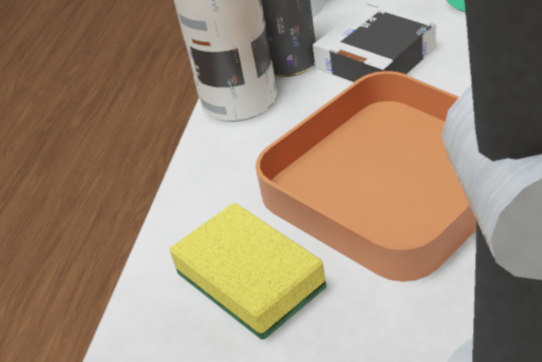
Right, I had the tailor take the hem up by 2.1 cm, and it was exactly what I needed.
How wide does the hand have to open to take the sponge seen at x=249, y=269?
Probably around 6.3 cm.

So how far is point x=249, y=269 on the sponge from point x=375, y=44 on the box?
Estimated: 26.9 cm.

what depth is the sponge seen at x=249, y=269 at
51.6 cm.

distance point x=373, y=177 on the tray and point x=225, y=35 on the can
roughly 15.8 cm

